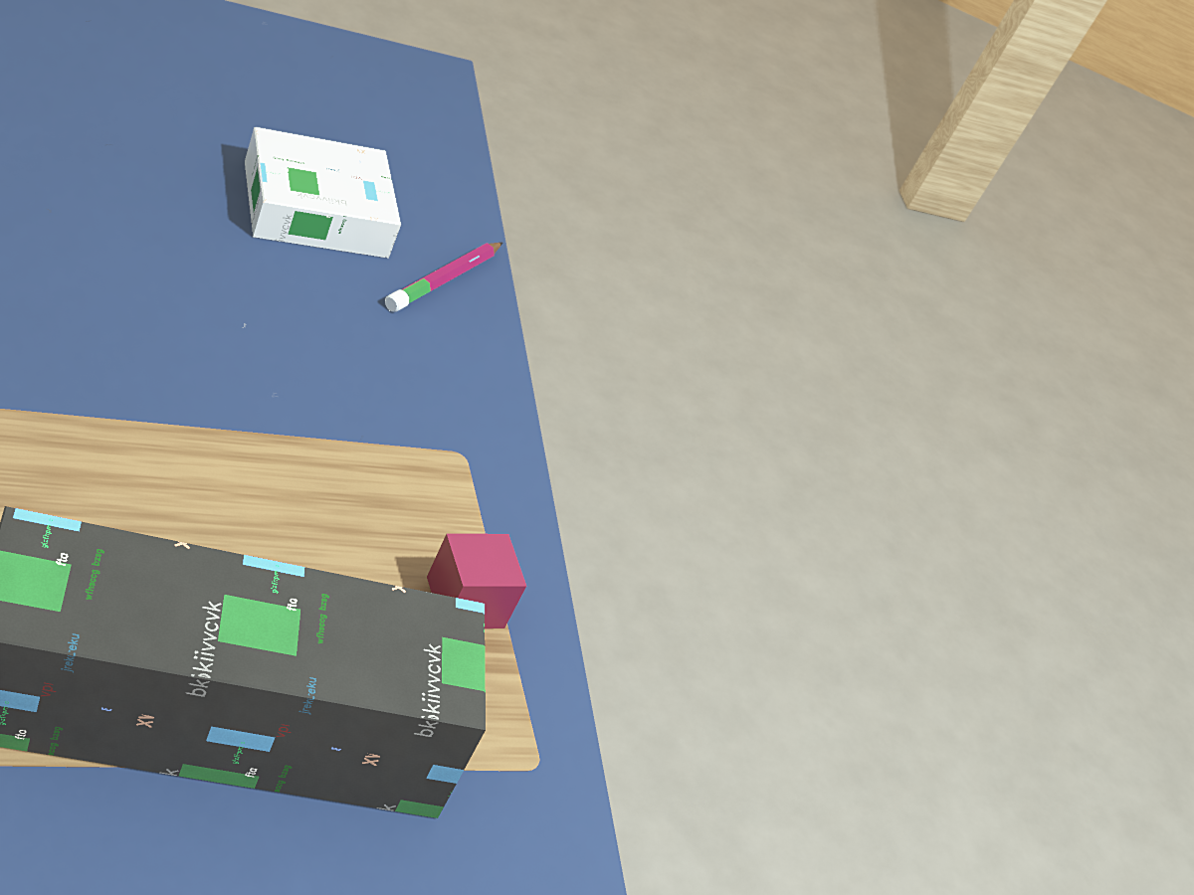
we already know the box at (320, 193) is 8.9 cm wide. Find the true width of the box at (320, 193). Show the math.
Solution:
Actual span = 8.9 cm (given)
Answer: 8.9 cm
